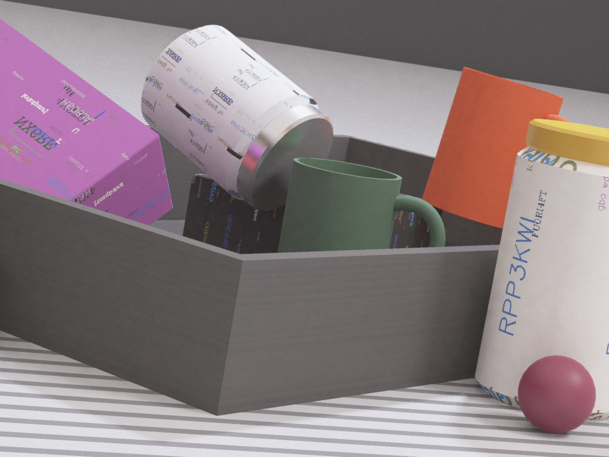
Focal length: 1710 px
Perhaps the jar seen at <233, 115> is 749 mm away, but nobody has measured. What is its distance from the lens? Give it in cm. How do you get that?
Physical span ≈ 11.8 cm
Opposite edges: (162, 52), (292, 164)
Span in pixels = √((292 - 162)² + (164 - 52)²) = 172 px
Depth = focal length · physical span / span in pixels = 1710 · 11.8 / 172 = 117.3 cm
